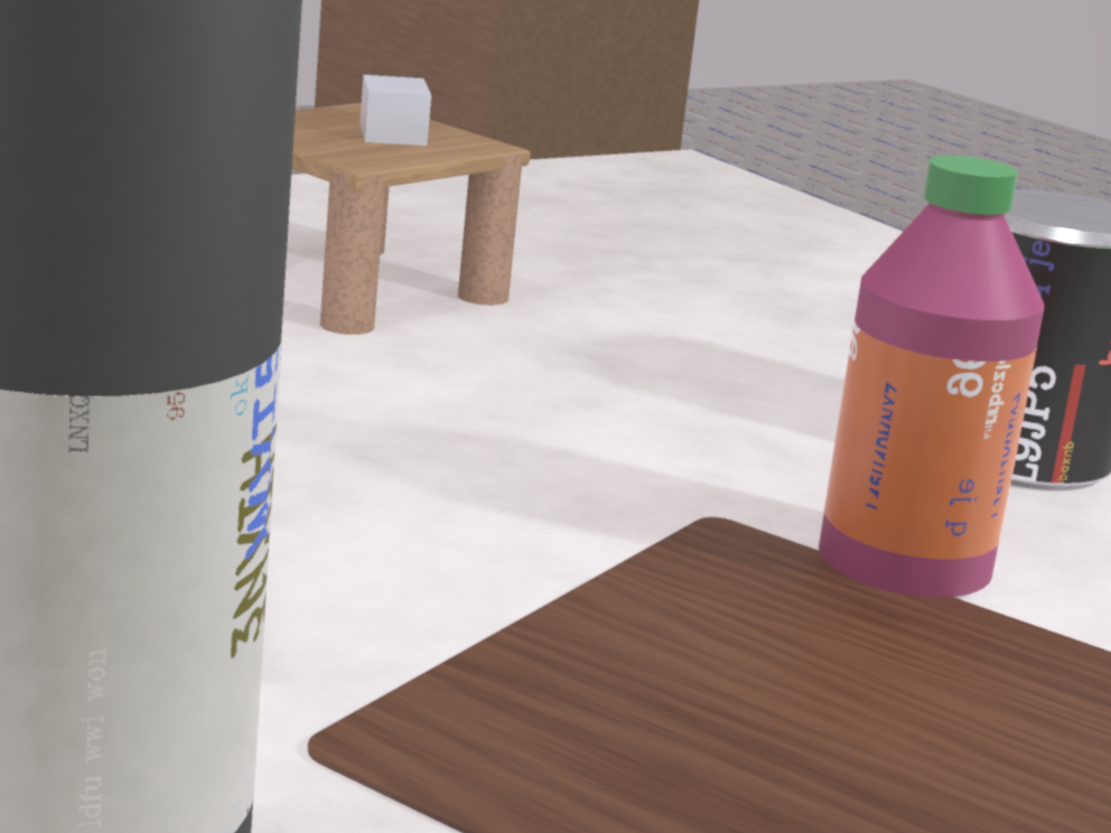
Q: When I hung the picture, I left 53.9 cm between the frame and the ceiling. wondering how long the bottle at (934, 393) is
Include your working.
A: Distance ≈ 69.8 cm
Opposite edges: (902, 594), (974, 157)
Size in pixels = √((974 - 902)² + (594 - 157)²) = 443 px
Focal length ≈ 2000 px
Actual size = distance × size in pixels / focal length = 69.8 × 443 / 2000 = 15.5 cm
